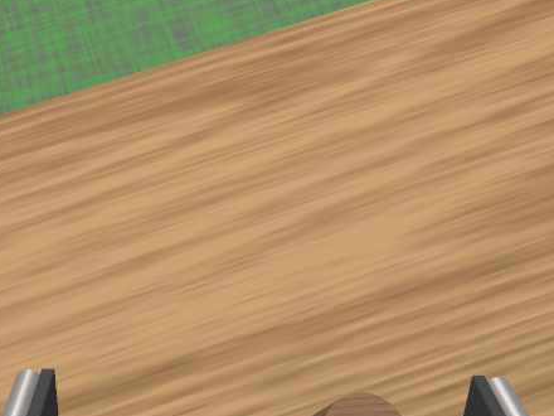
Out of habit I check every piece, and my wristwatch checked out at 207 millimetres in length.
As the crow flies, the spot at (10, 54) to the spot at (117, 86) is 56 millimetres.
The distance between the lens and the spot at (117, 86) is 317 millimetres.
